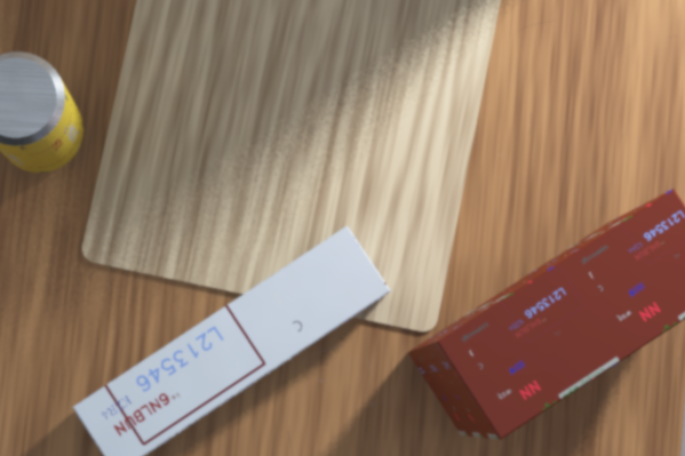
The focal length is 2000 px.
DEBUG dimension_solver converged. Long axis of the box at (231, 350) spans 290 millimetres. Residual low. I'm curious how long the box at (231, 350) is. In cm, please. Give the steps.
Physical span ~ 29.0 cm (given)
Answer: 29.0 cm
